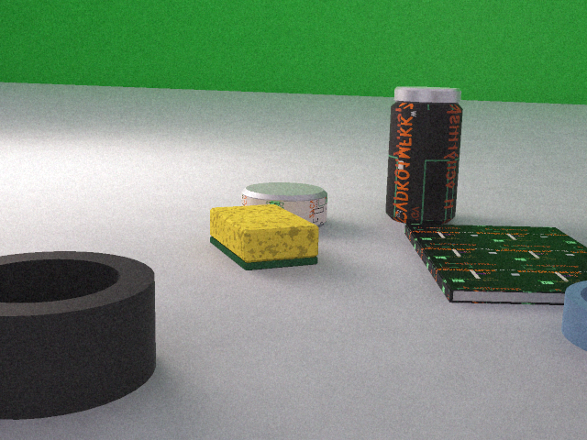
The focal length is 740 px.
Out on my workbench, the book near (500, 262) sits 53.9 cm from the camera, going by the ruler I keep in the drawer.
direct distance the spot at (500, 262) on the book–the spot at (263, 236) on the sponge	17.3 cm.
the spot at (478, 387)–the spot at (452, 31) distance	317.5 cm.
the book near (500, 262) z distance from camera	53.9 cm.
